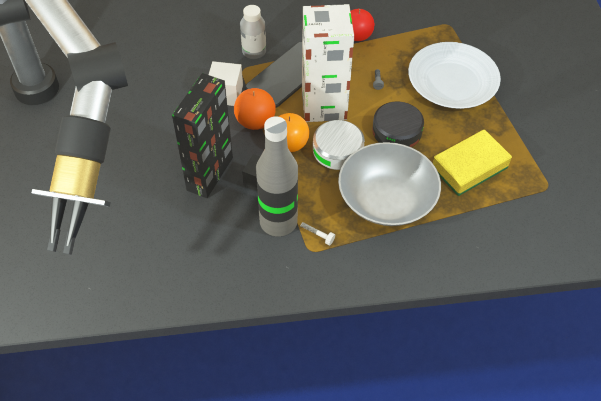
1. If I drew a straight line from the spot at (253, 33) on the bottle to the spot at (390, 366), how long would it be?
Somewhere around 85.1 cm.
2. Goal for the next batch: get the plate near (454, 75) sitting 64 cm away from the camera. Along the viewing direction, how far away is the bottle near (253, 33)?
It's 137.3 cm away.
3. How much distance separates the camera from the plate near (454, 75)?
Roughly 139.7 cm from the viewpoint.
